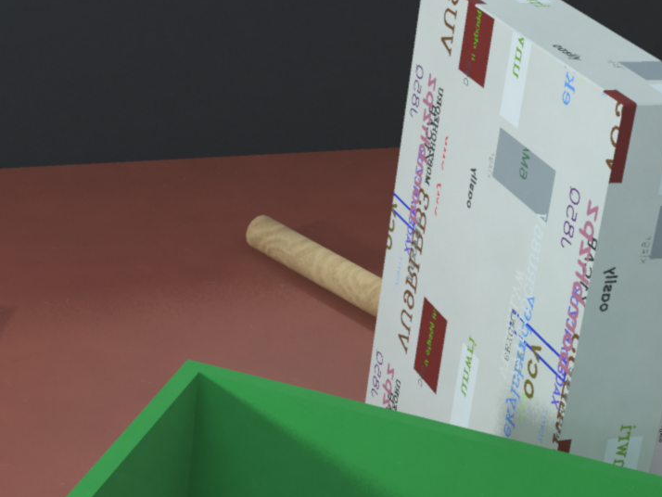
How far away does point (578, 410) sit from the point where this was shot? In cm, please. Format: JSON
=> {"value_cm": 76.6}
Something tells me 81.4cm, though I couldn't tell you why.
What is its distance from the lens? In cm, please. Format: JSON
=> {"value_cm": 76.6}
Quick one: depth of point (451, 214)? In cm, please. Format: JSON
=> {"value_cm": 86}
